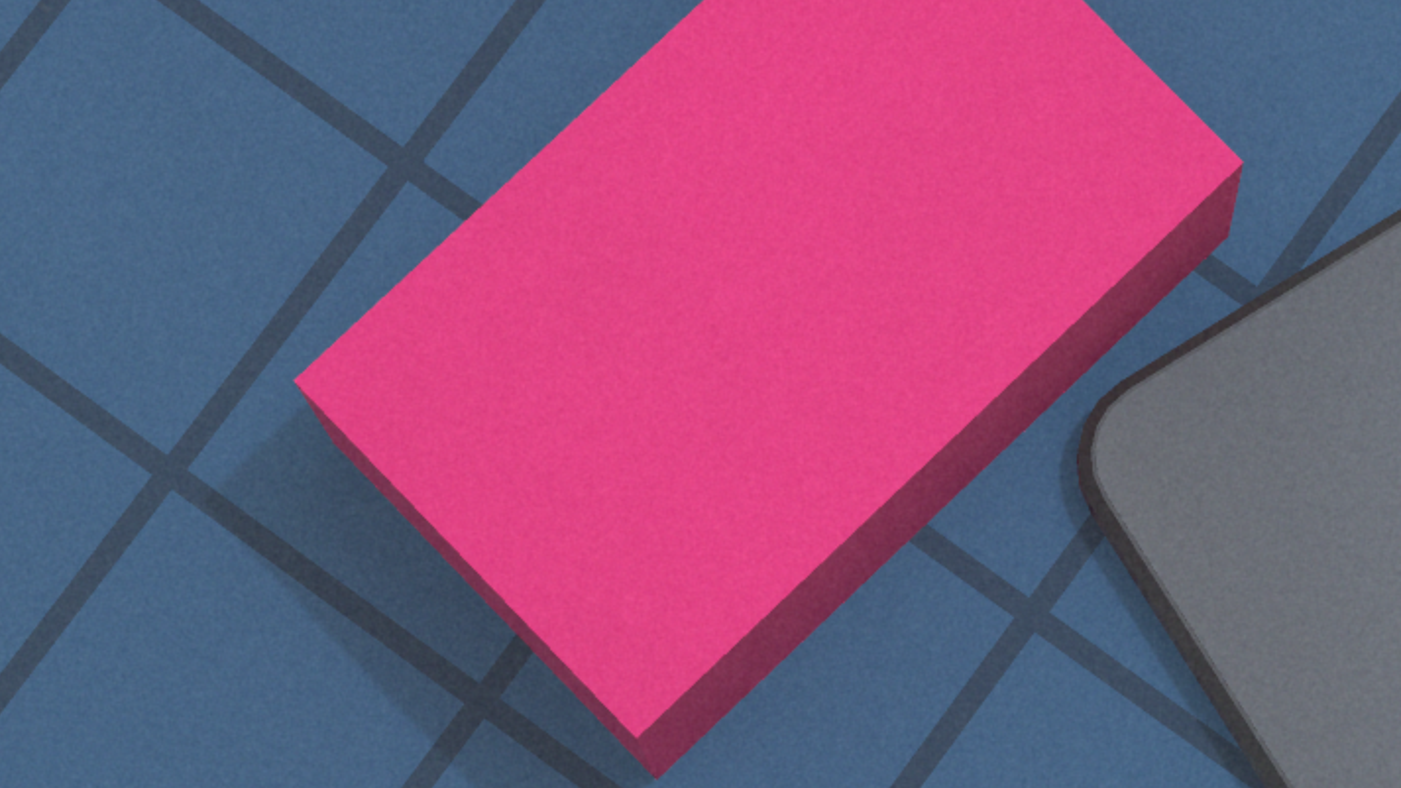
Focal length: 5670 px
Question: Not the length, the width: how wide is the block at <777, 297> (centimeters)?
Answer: 6.1

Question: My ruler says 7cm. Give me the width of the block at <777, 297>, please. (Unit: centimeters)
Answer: 7

